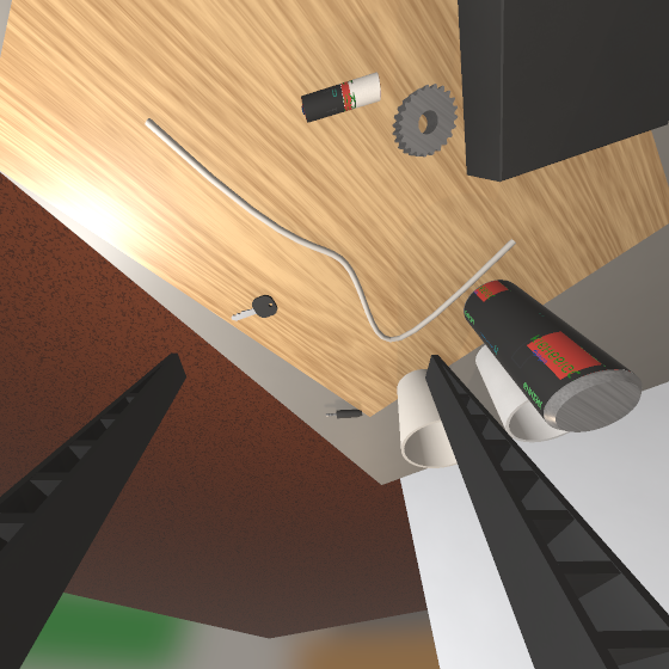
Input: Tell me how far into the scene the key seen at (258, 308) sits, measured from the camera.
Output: approx. 27.1 cm
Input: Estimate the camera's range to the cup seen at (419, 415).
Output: approx. 26.5 cm
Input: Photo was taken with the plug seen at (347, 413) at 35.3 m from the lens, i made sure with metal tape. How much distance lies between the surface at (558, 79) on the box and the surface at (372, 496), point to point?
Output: approx. 203.7 cm
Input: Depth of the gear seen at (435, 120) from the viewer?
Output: approx. 17.8 cm
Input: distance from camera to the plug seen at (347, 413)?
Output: Roughly 35.3 cm. The 35.3 m figure must have the wrong number or unit.
